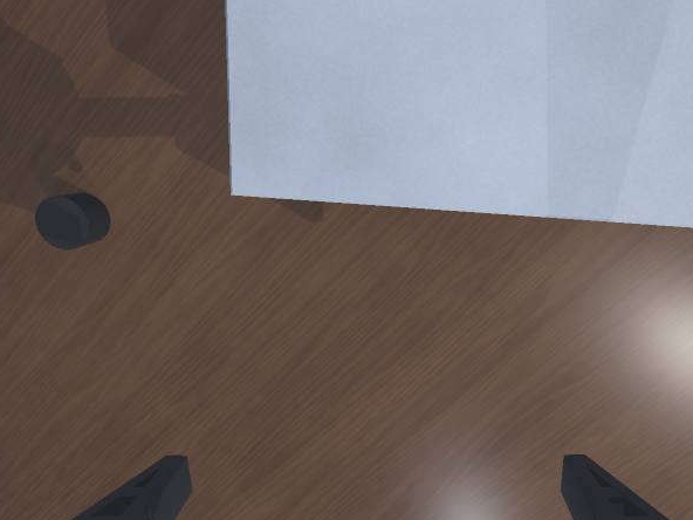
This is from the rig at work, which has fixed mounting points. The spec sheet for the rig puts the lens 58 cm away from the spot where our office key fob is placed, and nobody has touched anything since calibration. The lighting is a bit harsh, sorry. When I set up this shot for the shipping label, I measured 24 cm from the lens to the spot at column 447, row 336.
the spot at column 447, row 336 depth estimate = 24 cm.
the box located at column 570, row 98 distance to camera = 11 cm.
